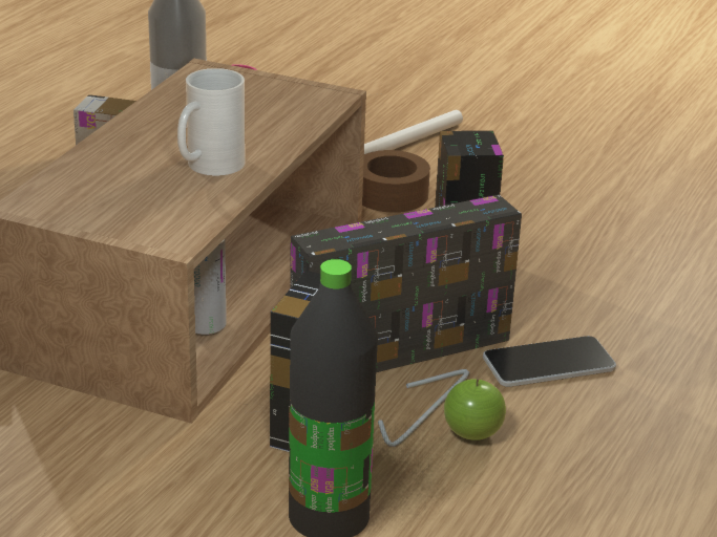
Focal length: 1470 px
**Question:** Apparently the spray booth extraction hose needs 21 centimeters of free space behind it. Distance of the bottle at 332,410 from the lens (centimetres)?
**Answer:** approx. 147 centimeters

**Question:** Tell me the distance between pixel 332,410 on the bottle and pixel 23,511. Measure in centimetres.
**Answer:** approx. 37 centimeters

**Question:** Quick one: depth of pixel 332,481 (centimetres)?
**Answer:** approx. 151 centimeters

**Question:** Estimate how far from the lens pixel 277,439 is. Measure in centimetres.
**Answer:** approx. 168 centimeters

